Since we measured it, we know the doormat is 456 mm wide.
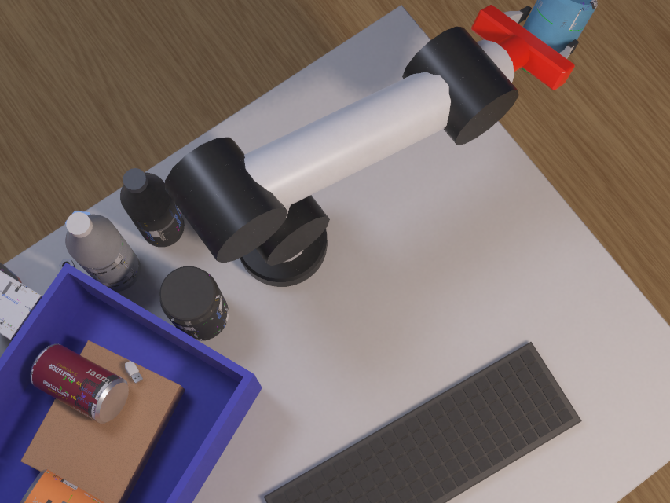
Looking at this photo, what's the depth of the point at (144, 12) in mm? Around 2441 mm
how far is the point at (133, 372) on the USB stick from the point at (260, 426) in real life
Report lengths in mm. Around 193 mm
